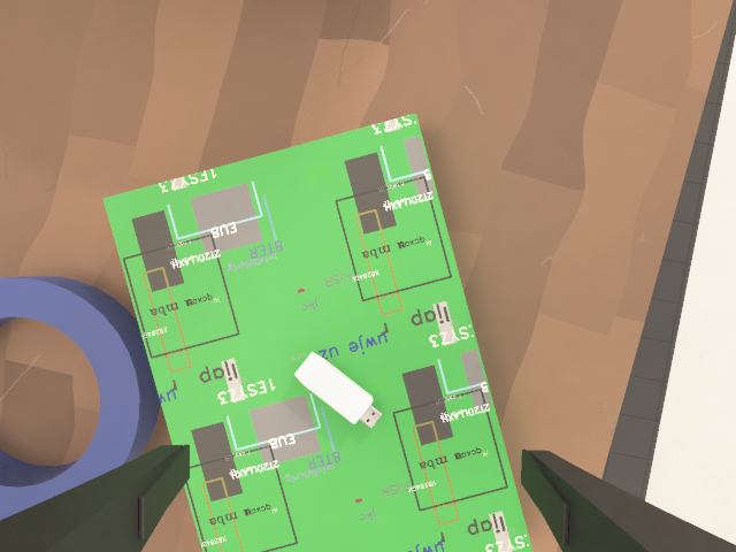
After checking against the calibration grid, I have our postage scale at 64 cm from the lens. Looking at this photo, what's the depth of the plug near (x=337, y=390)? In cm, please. 22.1 cm
